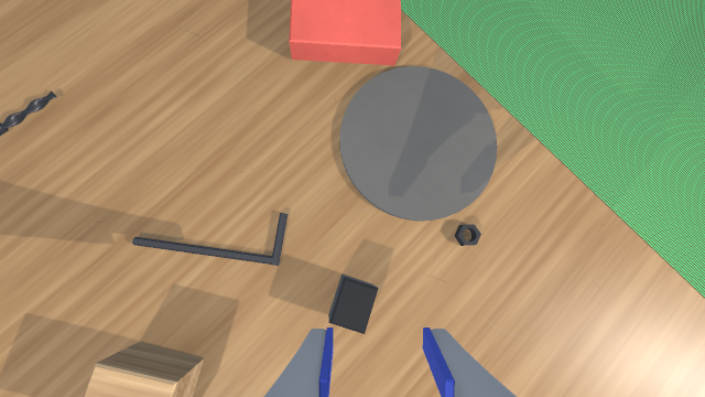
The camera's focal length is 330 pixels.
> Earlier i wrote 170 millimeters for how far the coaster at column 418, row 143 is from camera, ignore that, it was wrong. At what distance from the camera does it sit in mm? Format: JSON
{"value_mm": 216}
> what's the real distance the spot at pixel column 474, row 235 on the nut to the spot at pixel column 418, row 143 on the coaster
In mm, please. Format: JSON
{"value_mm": 68}
